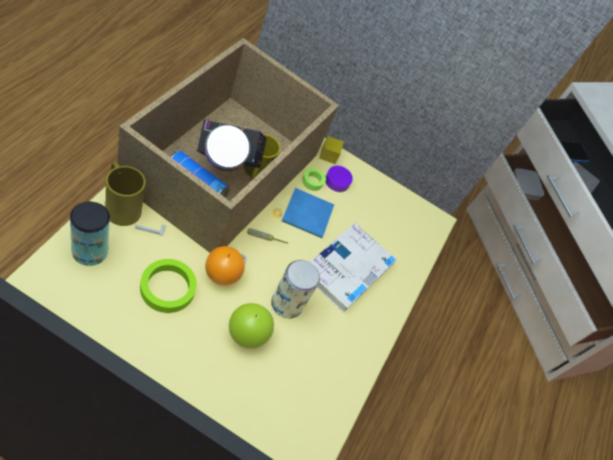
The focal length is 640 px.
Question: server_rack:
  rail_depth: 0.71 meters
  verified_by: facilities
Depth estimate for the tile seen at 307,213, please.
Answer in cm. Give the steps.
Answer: Actual size ~ 9.1 cm
Edges: (288, 204), (327, 221)
Apparent size = sqrt((327 - 288)**2 + (221 - 204)**2) = 43 px
Depth = focal length * actual size / apparent size = 640 * 9.1 / 43 = 135.4 cm
